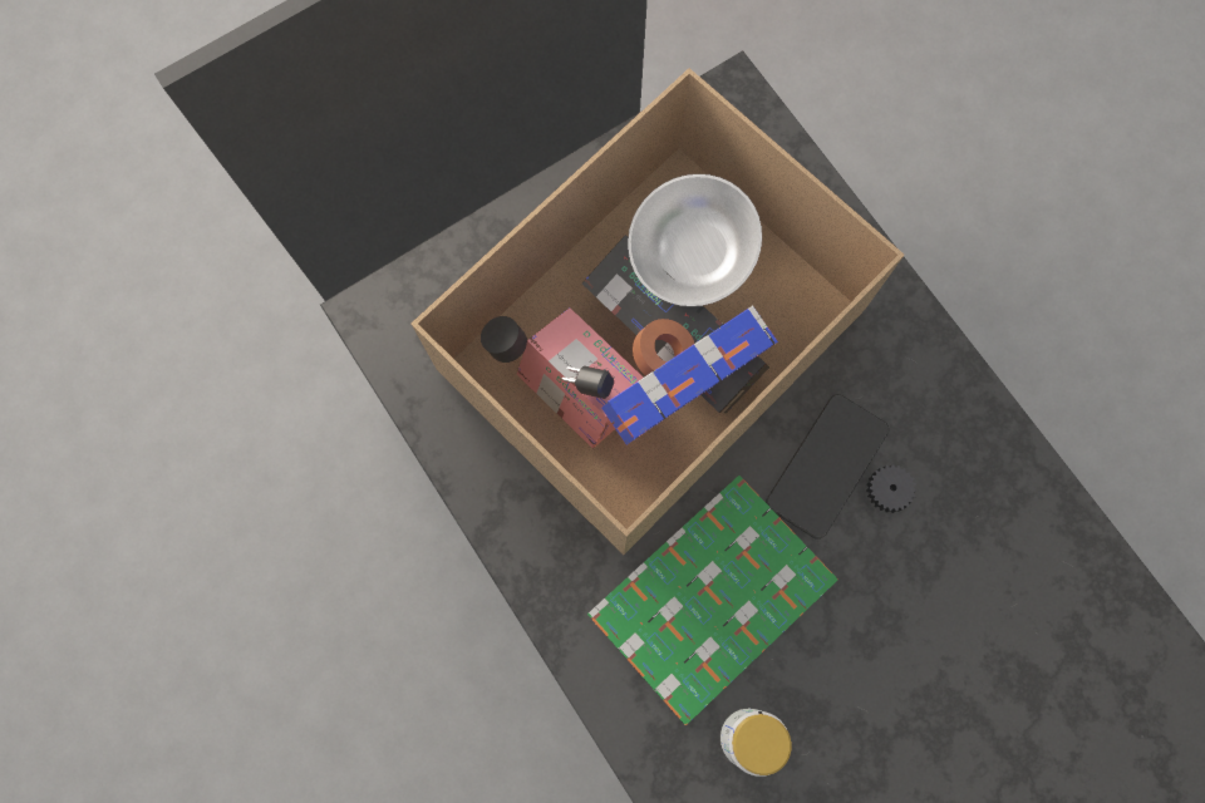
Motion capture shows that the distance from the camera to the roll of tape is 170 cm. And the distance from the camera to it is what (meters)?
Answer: 1.7 m.
